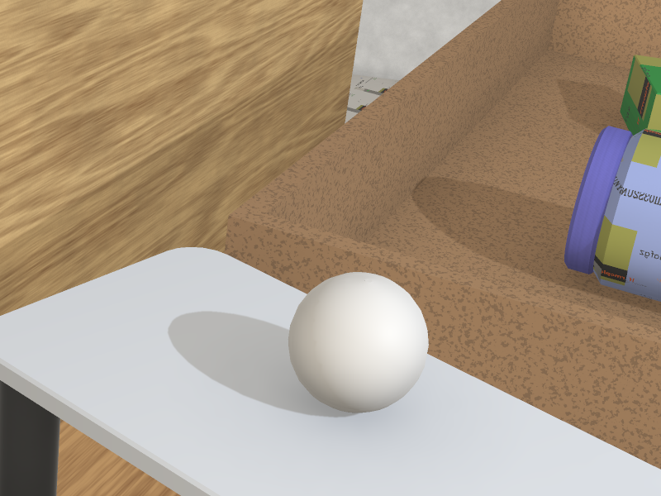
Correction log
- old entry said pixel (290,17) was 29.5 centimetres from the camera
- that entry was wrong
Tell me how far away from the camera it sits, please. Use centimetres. 107.5
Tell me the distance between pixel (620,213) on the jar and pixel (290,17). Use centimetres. 52.6
